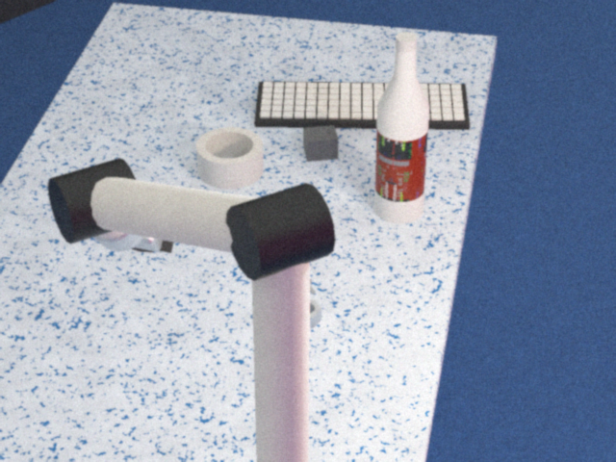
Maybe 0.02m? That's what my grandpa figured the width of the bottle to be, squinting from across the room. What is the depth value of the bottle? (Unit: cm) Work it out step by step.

Physical size ≈ 7.5 cm
Edge pixels: (376, 126), (427, 128)
Size in pixels = √((427 − 376)² + (128 − 126)²) = 51 px
Focal length ≈ 1470 px
Distance from the camera = focal length × physical size / size in pixels = 1470 × 7.5 / 51 = 216.2 cm
